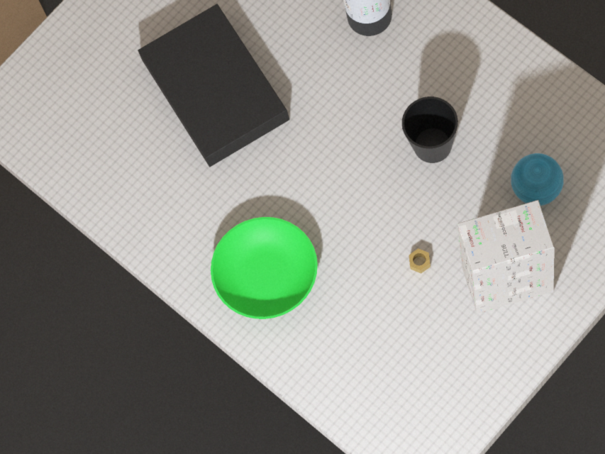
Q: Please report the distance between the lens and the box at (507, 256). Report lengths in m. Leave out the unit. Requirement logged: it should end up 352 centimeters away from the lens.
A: 2.53
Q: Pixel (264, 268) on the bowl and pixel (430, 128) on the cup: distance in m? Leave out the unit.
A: 0.28
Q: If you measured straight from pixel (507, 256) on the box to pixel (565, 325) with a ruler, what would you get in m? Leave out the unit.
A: 0.19
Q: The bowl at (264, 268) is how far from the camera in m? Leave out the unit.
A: 2.74
